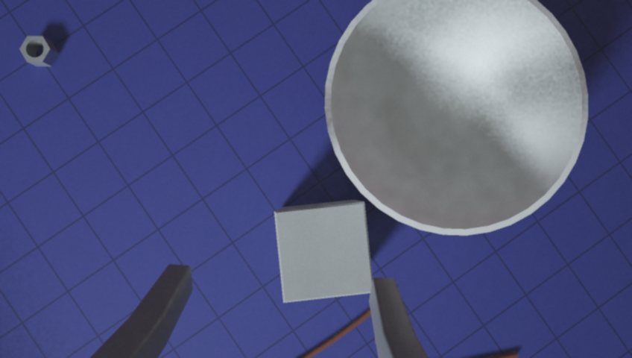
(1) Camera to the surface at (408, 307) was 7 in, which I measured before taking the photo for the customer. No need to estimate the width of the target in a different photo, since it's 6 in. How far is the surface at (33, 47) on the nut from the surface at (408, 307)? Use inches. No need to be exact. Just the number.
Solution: 9
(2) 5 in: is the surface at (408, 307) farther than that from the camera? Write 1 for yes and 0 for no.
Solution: 1
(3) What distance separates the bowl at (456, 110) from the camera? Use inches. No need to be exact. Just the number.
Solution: 7
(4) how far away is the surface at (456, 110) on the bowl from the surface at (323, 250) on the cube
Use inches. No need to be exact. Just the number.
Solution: 4
